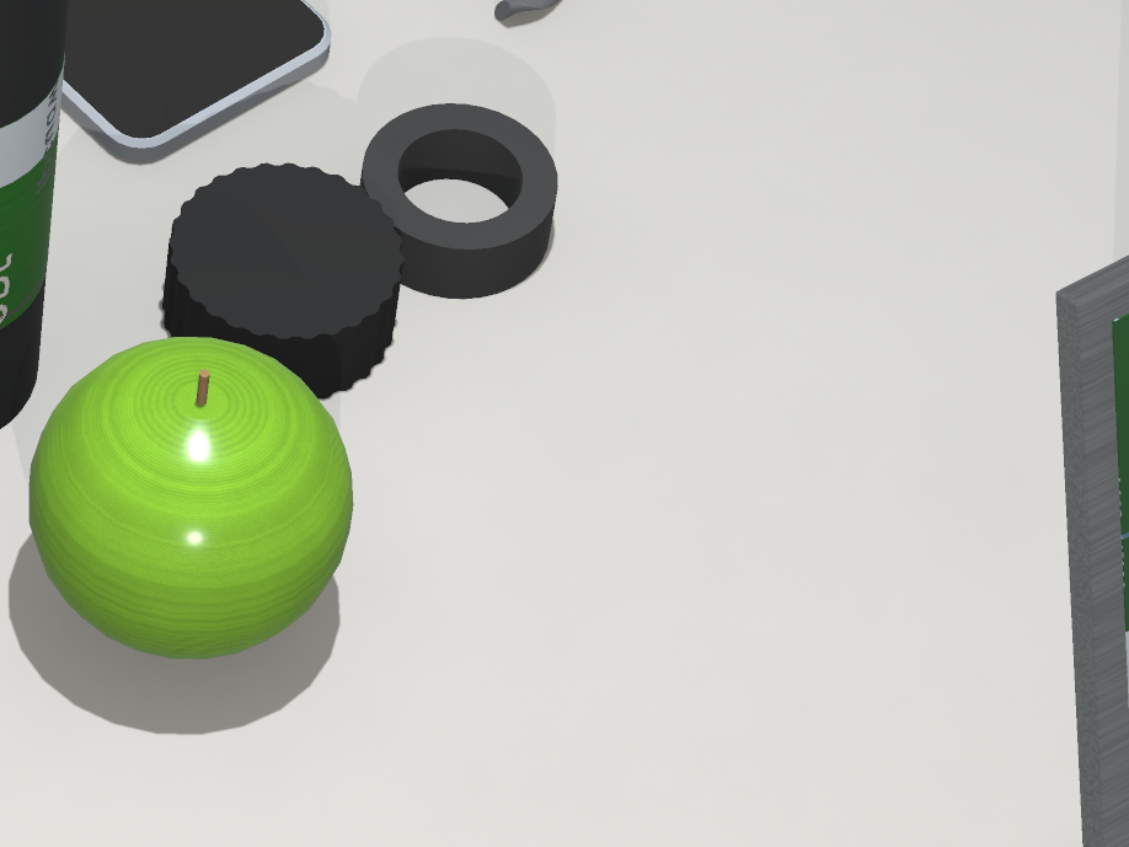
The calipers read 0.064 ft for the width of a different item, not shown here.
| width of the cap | 0.2 ft. |
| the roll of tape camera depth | 6 ft. |
